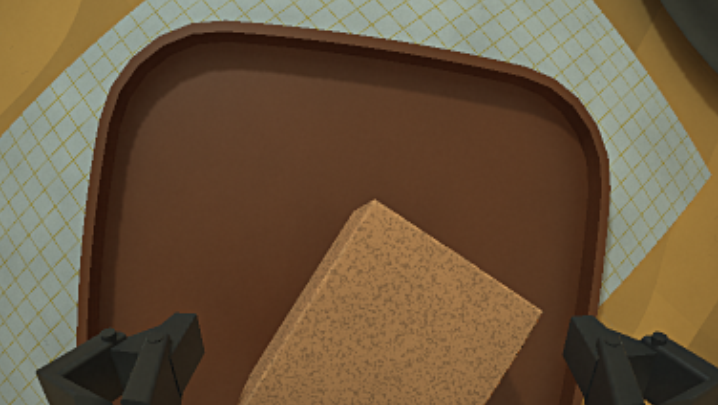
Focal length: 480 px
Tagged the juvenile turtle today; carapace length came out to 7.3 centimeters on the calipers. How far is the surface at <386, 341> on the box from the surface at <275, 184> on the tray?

9.7 centimeters

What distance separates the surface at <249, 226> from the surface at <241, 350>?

5.3 centimeters

